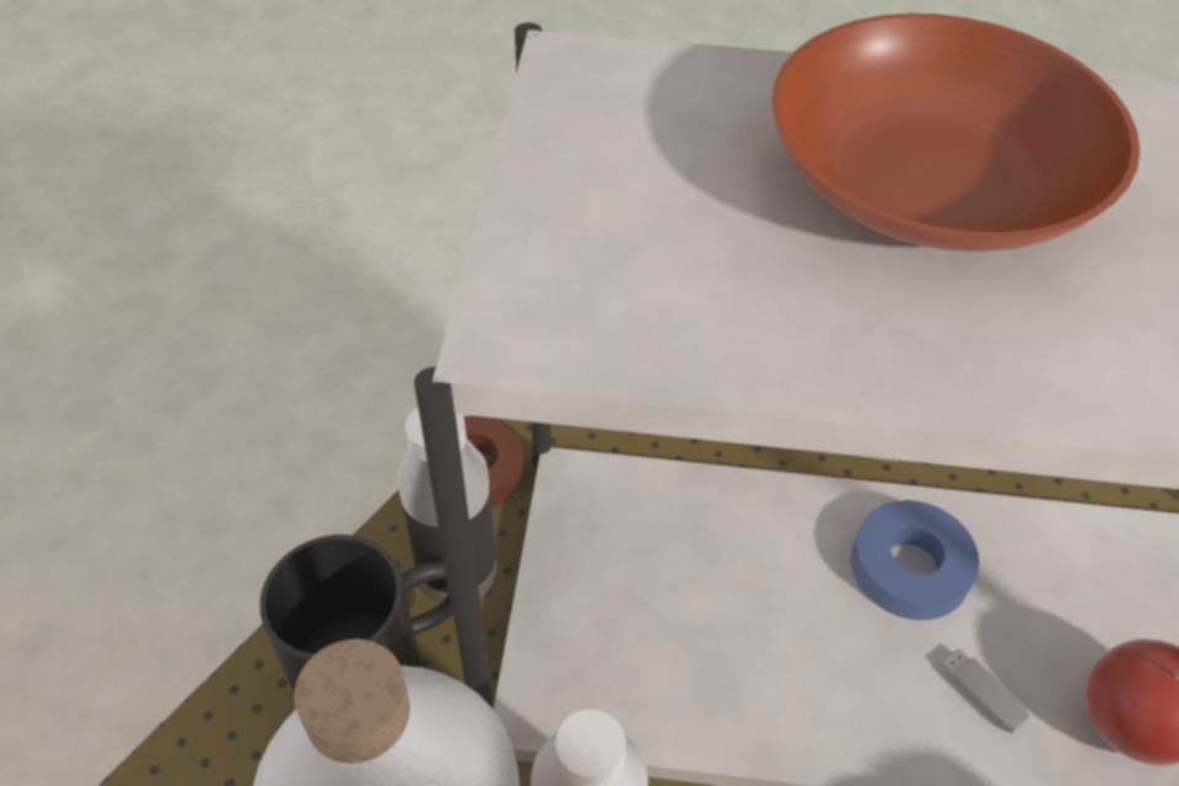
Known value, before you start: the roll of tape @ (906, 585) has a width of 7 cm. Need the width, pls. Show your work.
Real size ~ 7.0 cm (given)
No estimate is needed, so the answer is 7.0 cm.
